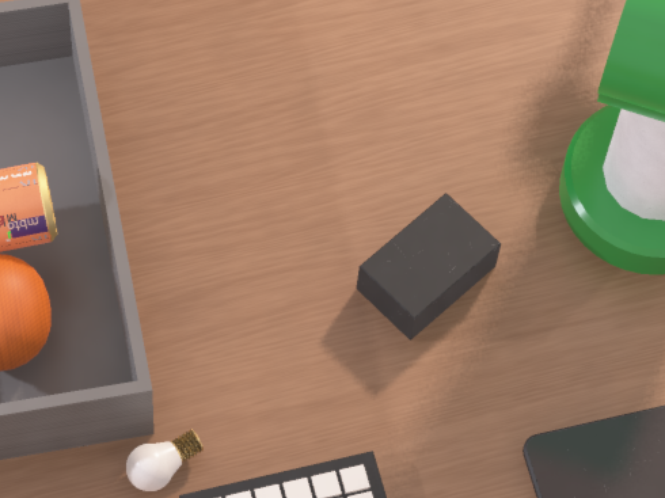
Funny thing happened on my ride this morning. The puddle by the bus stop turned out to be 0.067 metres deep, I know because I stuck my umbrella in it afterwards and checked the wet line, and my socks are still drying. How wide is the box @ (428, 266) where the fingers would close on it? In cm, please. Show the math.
Distance ≈ 166.7 cm
Edges: (399, 233), (457, 299)
Apparent size = sqrt((457 - 399)^2 + (299 - 233)^2) = 88 px
Focal length ≈ 2490 px
True size = distance * apparent size / focal length = 166.7 * 88 / 2490 = 5.9 cm
